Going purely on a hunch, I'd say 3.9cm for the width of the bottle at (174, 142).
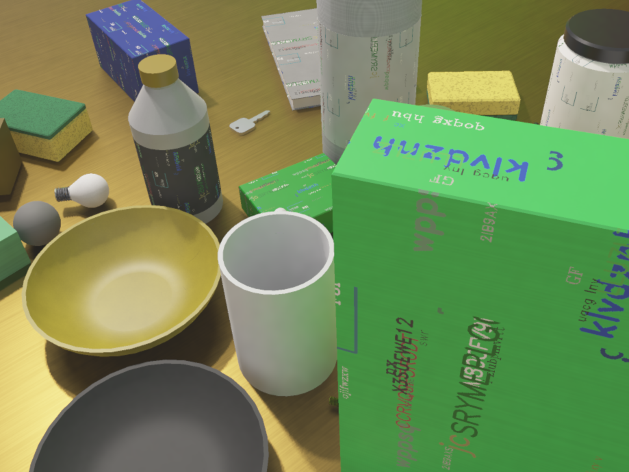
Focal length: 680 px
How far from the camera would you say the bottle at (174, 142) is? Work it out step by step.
Physical size ≈ 6.4 cm
Edge pixels: (135, 147), (211, 133)
Apparent size = √((211 − 135)² + (147 − 133)²) = 77 px
Distance = focal length × physical size / apparent size = 680 × 6.4 / 77 = 56.5 cm
